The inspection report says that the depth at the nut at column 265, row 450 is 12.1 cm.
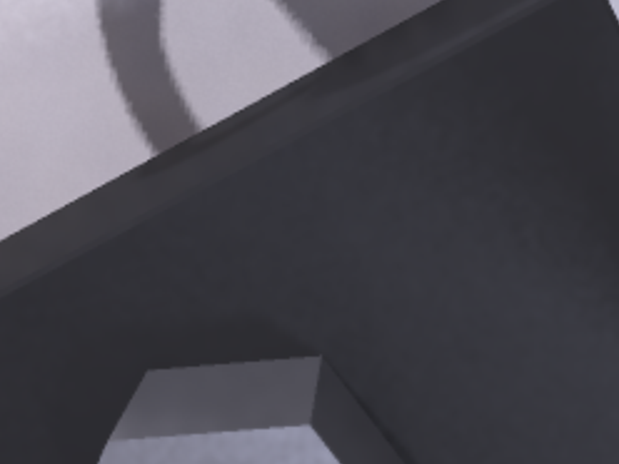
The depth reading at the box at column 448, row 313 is 13.7 cm.
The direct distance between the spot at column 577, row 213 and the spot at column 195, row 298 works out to 4.8 cm.
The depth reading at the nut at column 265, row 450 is 12.1 cm.
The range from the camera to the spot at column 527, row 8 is 12.7 cm.
